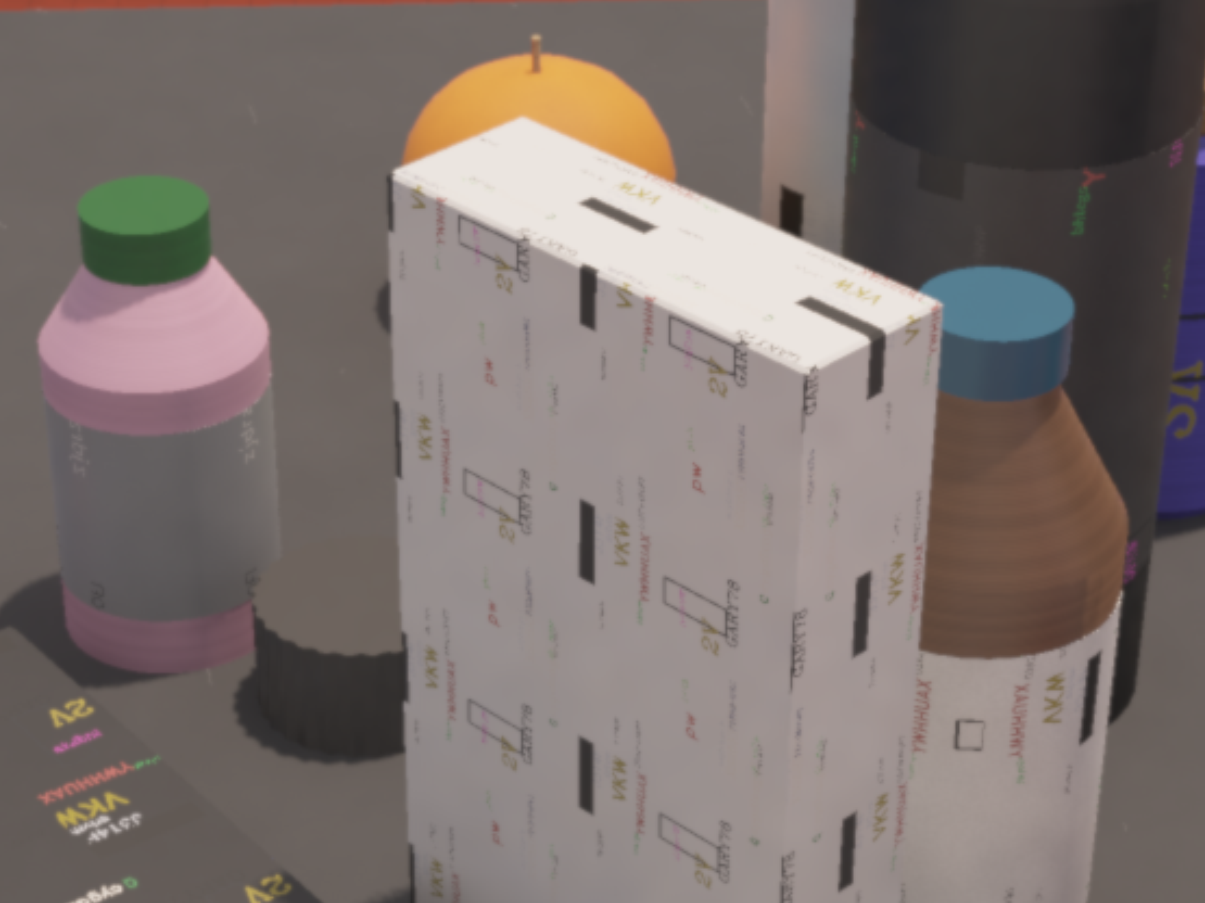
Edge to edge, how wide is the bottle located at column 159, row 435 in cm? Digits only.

5.2

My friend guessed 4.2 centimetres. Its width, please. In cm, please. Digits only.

5.2

